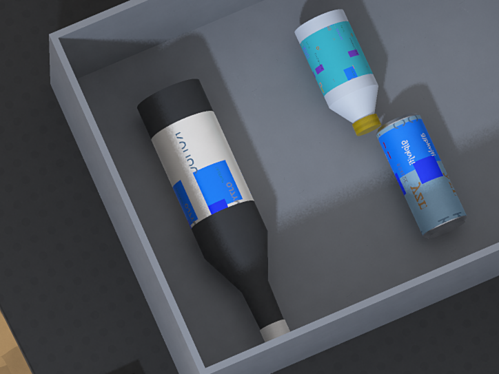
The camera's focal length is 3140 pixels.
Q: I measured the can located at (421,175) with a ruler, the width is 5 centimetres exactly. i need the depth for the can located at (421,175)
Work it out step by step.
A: Real size = 5.0 cm (from the question)
Opposite edges: (400, 185), (442, 165)
Apparent size = sqrt((442 - 400)^2 + (185 - 165)^2) = 47 px
Distance from the camera = focal length * real size / apparent size = 3140 * 5.0 / 47 = 334.0 cm
